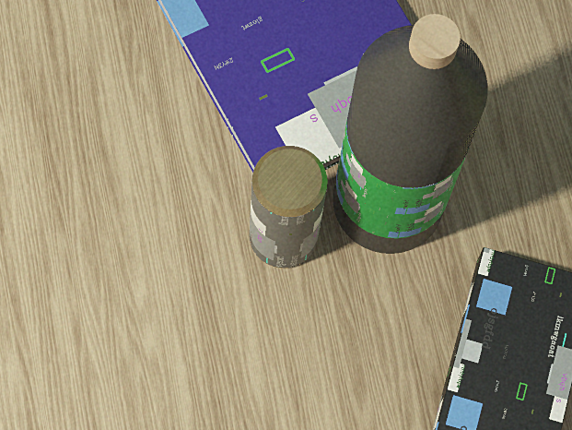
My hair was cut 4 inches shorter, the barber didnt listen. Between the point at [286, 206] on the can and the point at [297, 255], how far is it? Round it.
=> ~4 inches
